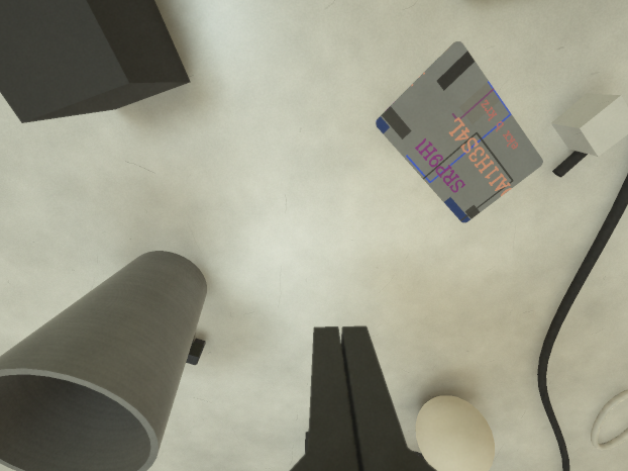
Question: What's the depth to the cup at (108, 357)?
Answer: 11.9 centimetres

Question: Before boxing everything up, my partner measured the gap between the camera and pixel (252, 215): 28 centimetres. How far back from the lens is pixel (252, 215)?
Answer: 28 centimetres

